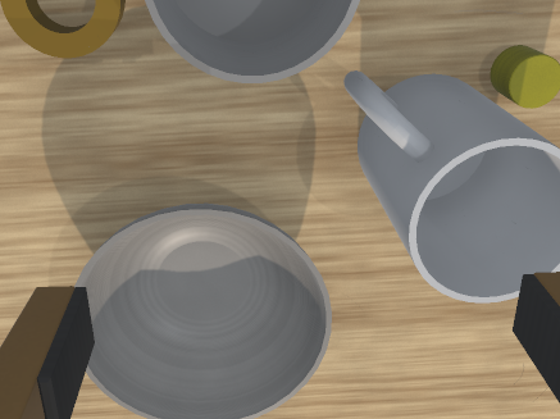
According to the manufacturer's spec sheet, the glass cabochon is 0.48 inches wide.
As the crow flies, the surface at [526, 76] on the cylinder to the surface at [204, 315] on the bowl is 9 inches.
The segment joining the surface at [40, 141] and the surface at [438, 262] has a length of 8 inches.
